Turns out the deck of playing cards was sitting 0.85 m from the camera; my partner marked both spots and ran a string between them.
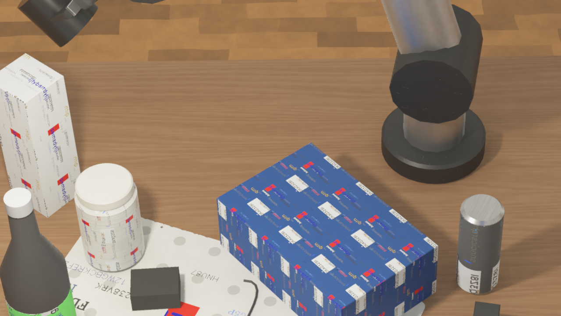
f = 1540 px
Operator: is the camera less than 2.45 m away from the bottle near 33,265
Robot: Yes.
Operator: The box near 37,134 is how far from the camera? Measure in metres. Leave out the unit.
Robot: 1.97
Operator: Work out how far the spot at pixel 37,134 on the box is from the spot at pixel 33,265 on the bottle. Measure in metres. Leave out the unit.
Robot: 0.3
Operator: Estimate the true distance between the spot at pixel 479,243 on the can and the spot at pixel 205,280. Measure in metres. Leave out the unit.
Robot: 0.36
